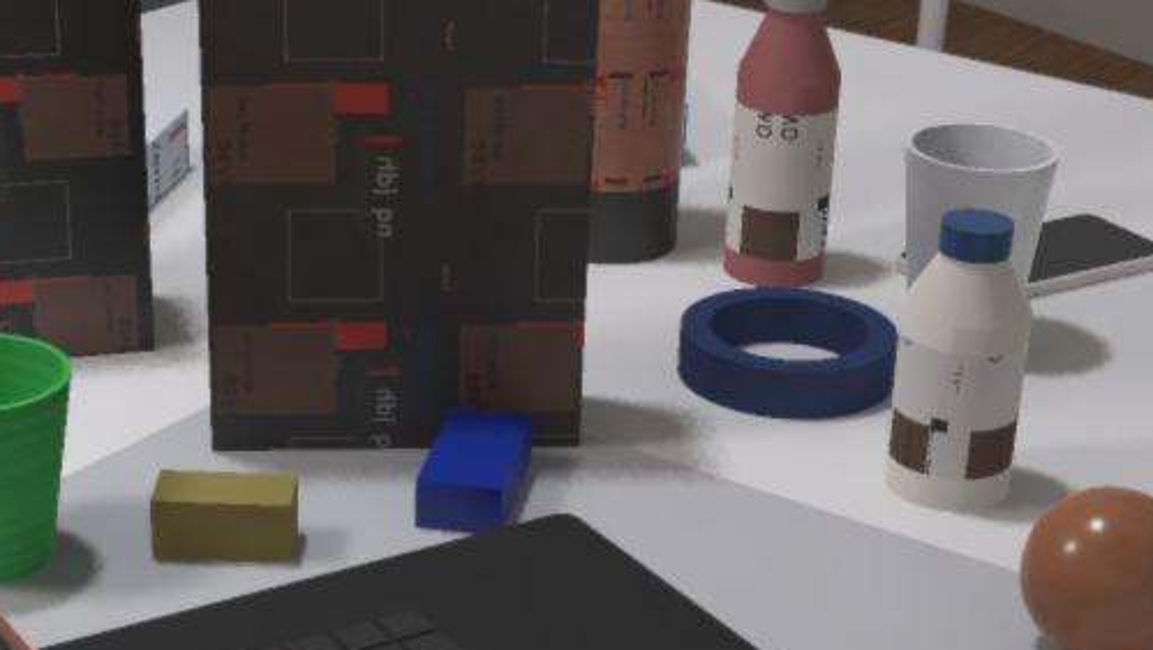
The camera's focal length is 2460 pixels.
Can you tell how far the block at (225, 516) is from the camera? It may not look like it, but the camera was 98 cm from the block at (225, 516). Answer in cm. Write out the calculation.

Depth ≈ 98.0 cm, as given
There's nothing to calculate: the depth is 98.0 cm.
